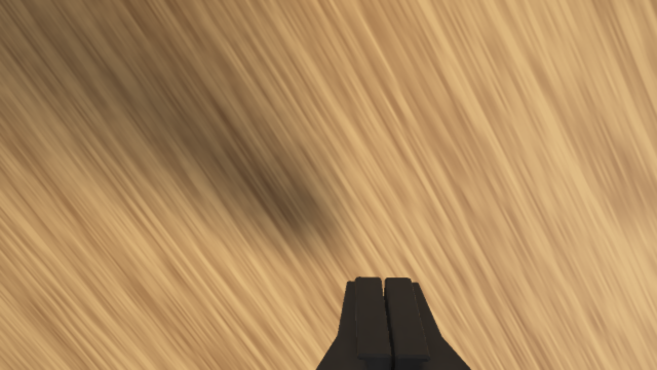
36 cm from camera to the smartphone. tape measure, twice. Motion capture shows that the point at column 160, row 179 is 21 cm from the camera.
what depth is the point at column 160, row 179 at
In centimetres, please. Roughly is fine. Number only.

21

